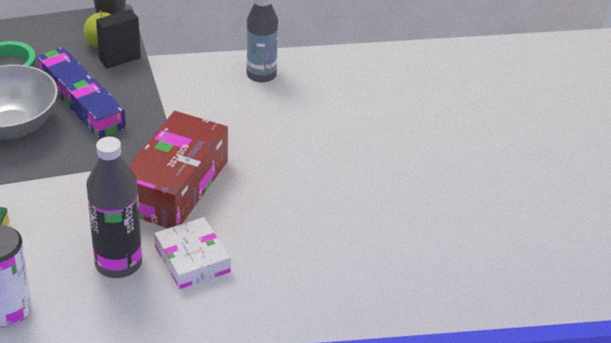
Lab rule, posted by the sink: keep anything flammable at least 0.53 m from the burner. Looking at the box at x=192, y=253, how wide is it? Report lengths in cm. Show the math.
Depth ~ 151.4 cm
Endpoints: (164, 262), (220, 243)
Apparent span = sqrt((220 - 164)**2 + (262 - 243)**2) = 59 px
Focal length ~ 1140 px
Physical span = depth * apparent span / focal length = 151.4 * 59 / 1140 = 7.8 cm
